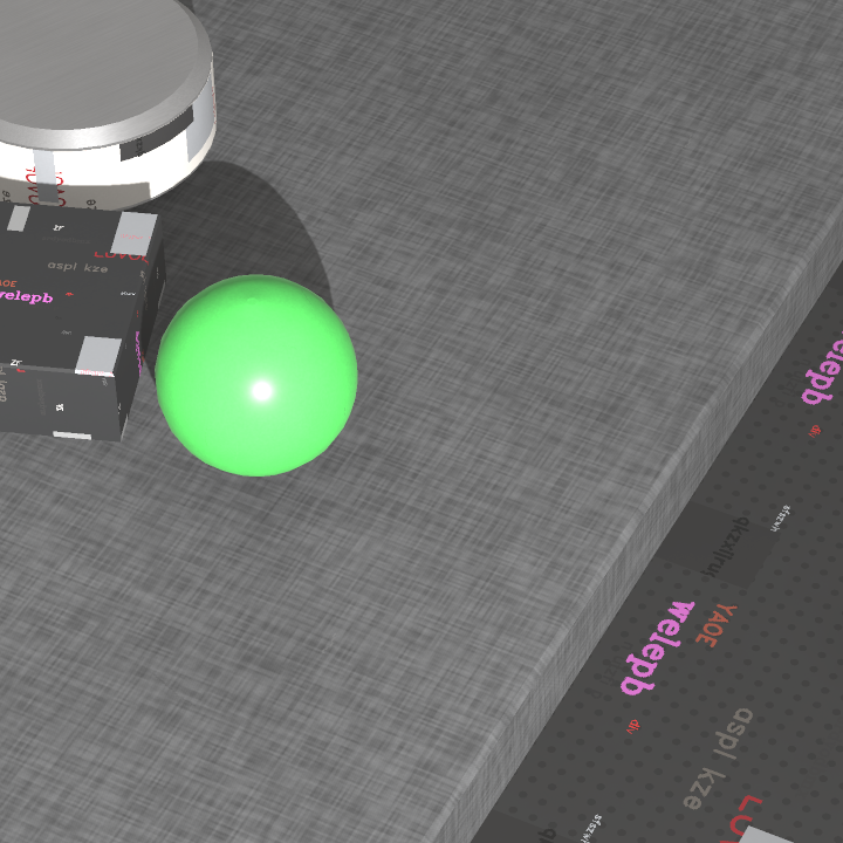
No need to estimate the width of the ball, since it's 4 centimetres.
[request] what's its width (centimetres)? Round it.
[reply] 4
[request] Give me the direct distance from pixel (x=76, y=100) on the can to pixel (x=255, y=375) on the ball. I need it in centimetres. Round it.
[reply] 11
